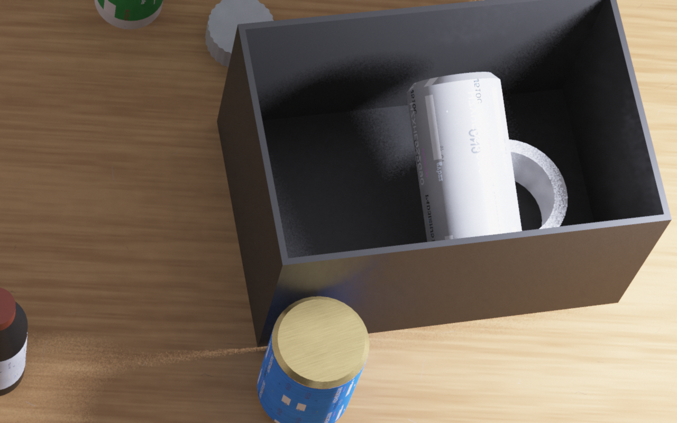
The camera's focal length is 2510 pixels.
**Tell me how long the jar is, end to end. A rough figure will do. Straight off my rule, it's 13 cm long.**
The answer is 13 cm.

